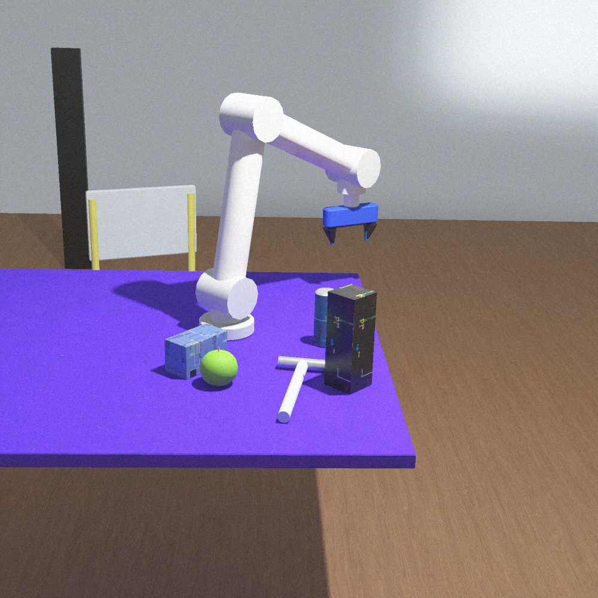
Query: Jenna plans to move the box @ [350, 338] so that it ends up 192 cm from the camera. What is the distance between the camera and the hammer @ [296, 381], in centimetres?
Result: 188 cm
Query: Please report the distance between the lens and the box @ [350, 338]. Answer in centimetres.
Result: 184 cm
